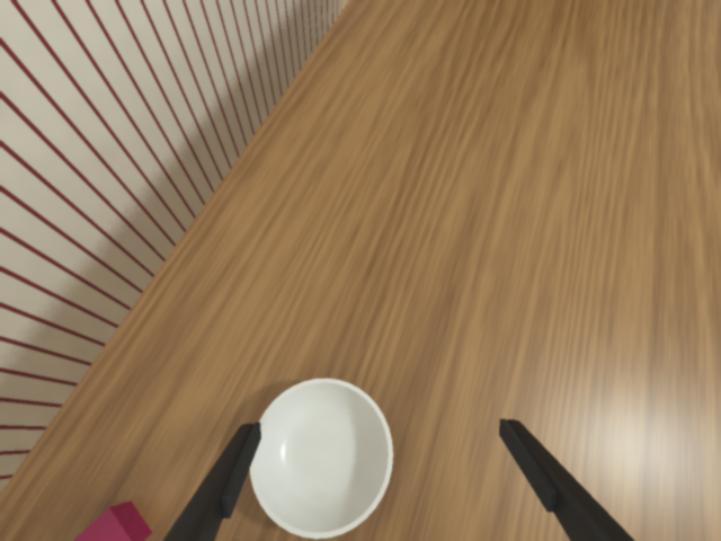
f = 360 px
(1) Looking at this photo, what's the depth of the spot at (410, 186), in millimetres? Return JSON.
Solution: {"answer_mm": 369}
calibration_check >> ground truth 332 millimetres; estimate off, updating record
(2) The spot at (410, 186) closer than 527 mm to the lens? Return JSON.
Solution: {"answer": true}
